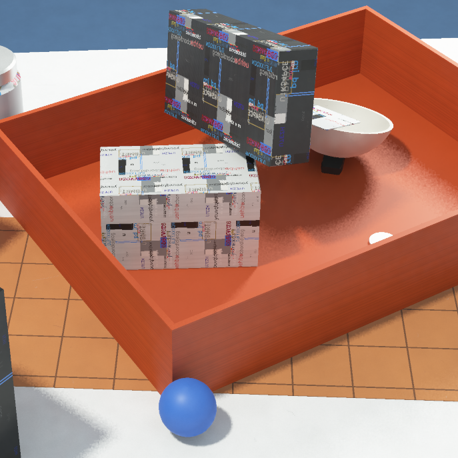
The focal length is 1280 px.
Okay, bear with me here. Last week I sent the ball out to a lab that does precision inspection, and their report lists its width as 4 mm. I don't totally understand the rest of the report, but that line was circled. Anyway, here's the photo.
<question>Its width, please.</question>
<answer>Roughly 4 cm. The 4 mm figure must have the wrong number or unit.</answer>
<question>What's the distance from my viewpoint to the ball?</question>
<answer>~86 cm</answer>
